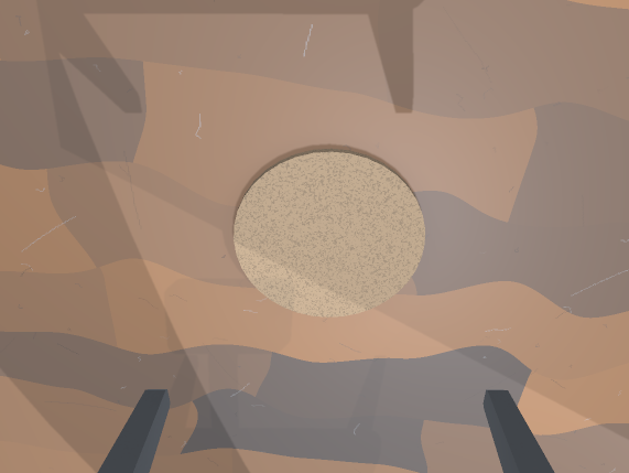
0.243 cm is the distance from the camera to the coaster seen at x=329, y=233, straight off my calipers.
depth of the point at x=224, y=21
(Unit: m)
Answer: It's about 0.2 meters away.
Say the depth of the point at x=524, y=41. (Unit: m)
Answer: Depth: 0.201 meters.
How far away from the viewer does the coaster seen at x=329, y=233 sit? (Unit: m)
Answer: 0.243 cm can't be right. It looks like about 0.243 meters.
